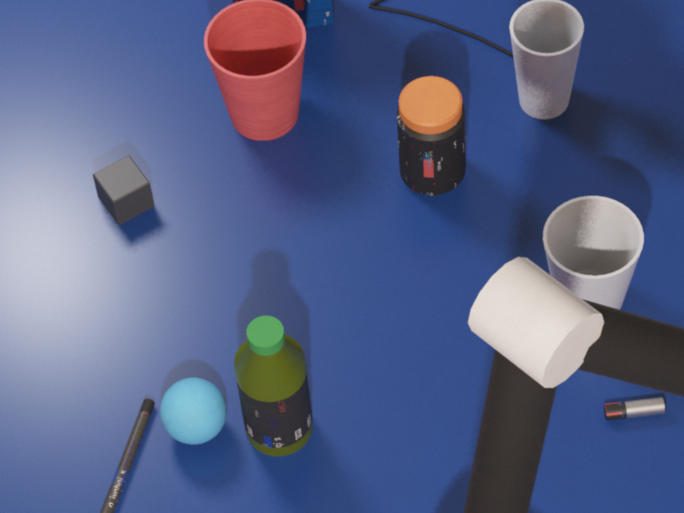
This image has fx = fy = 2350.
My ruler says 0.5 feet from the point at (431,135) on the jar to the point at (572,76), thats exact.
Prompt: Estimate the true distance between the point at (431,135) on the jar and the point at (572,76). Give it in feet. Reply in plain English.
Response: Using the given value, 0.5 feet.

